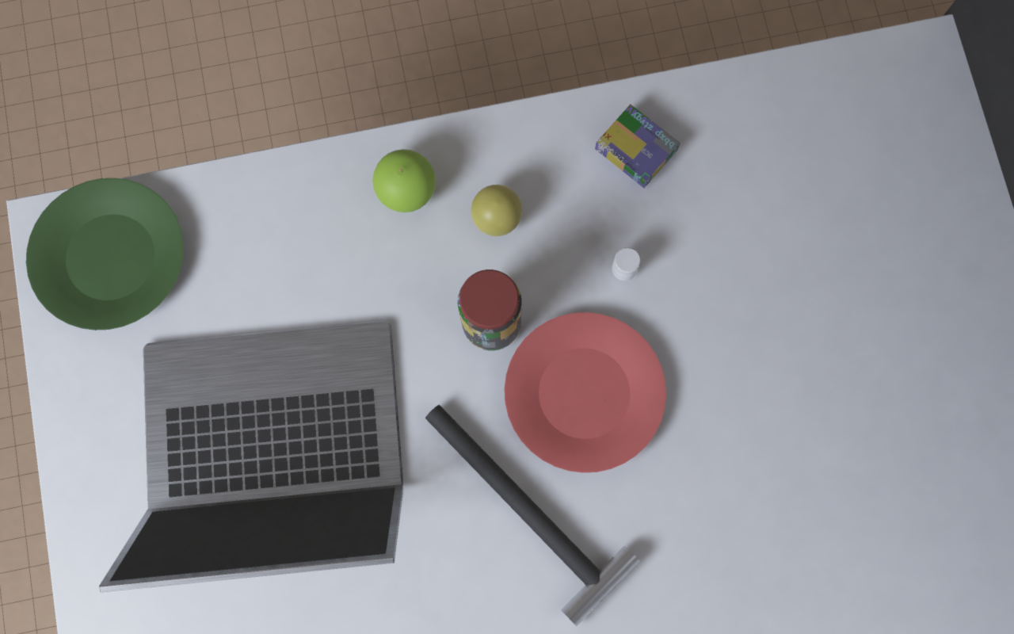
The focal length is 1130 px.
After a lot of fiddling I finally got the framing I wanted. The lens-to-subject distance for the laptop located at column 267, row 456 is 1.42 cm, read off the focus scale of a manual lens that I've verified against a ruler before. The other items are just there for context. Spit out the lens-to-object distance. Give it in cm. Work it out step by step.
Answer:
1.42 cm can't be right, so I'll go by the picture.
True size ~ 31.7 cm
Edge pixels: (147, 465), (399, 441)
Apparent size = sqrt((399 - 147)**2 + (465 - 441)**2) = 253 px
Depth = focal length * true size / apparent size = 1130 * 31.7 / 253 = 141.6 cm
